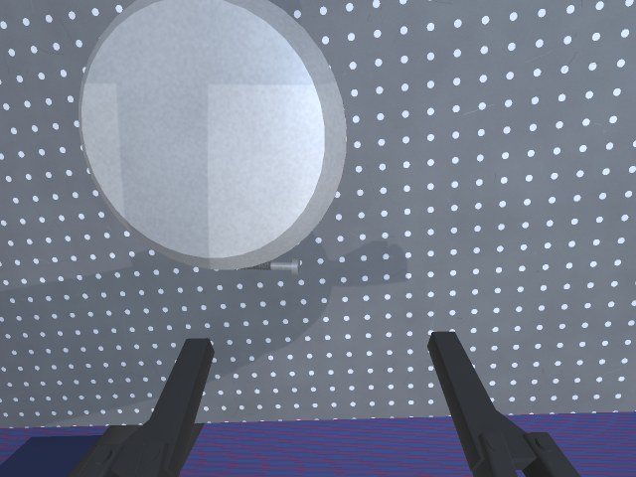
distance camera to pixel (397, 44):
16.6 centimeters
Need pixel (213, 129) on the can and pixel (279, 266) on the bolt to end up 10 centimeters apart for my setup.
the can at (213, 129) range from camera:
5.4 centimeters
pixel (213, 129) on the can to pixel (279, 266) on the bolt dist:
14.5 centimeters
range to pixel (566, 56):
16.3 centimeters
